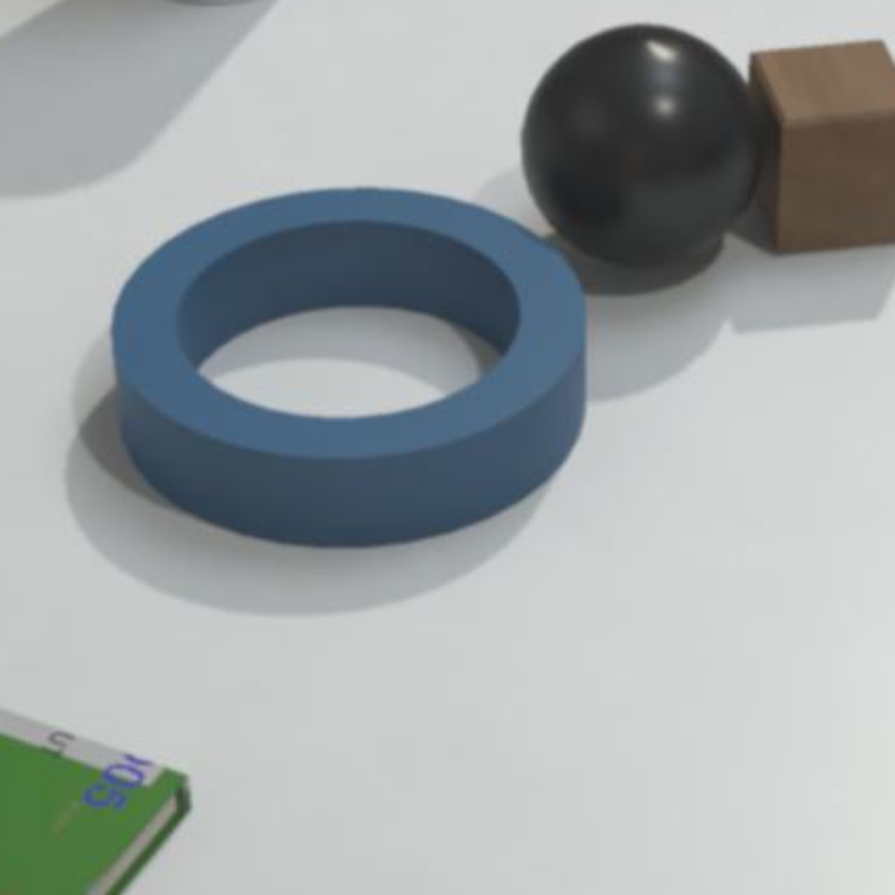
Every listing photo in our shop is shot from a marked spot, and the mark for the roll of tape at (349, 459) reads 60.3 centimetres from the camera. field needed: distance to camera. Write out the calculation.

Depth ≈ 60.3 cm (from the question)
Answer: 60.3 cm
